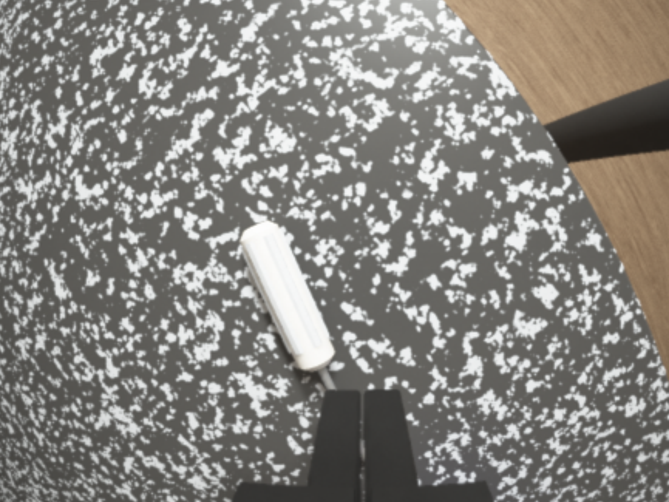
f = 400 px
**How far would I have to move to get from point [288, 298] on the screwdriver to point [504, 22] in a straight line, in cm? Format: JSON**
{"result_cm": 93}

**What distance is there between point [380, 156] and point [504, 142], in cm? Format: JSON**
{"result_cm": 5.2}

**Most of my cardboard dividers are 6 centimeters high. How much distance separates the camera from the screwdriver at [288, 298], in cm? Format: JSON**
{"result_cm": 14.8}

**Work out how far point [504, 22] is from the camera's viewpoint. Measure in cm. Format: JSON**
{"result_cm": 76.7}

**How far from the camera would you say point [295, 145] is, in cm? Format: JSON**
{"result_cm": 15.7}

